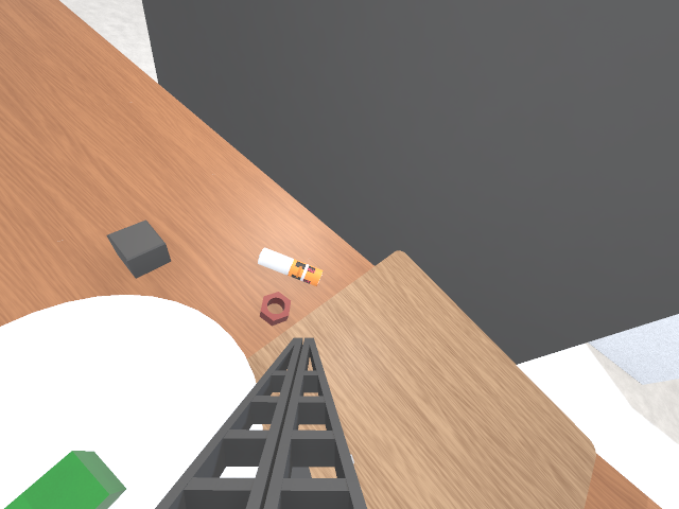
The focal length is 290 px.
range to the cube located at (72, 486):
0.151 metres.
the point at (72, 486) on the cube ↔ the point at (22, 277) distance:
0.172 metres.
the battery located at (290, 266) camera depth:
0.288 metres.
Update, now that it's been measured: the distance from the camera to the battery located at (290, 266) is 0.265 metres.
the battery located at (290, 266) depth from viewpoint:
0.265 metres.
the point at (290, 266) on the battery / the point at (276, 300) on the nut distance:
0.033 metres.
